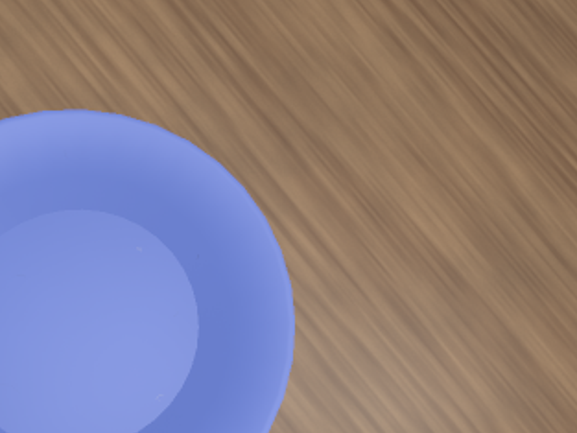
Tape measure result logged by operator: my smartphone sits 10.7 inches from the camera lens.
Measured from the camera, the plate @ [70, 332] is 12.8 inches away.
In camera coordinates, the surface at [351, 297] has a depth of 14 inches.
